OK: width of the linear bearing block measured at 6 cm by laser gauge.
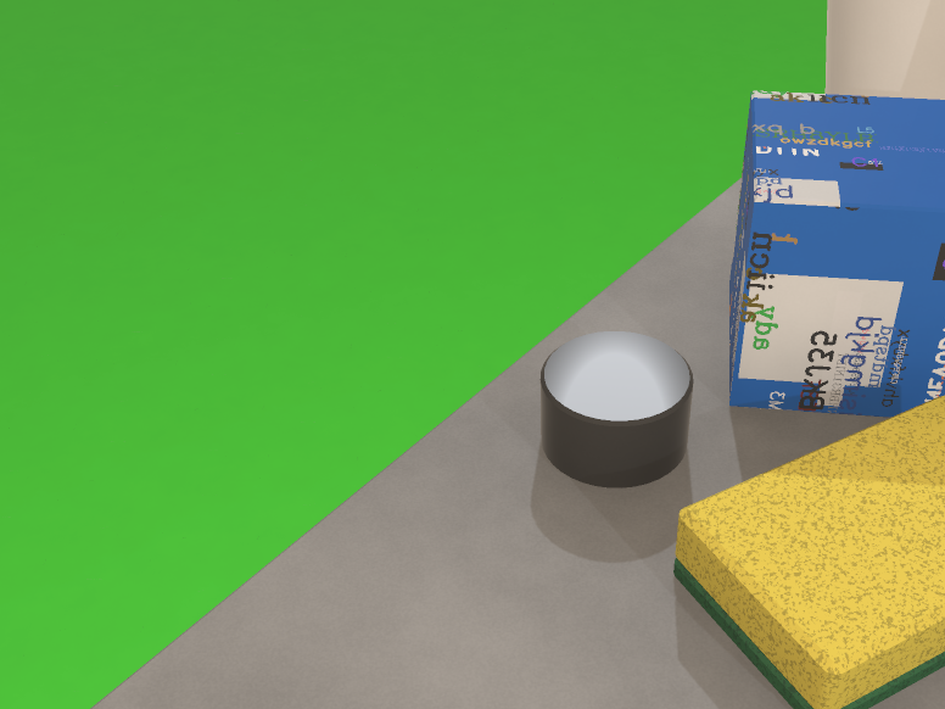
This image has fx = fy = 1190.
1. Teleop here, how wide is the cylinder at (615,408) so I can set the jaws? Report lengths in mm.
41
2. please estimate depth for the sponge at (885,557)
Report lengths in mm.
283
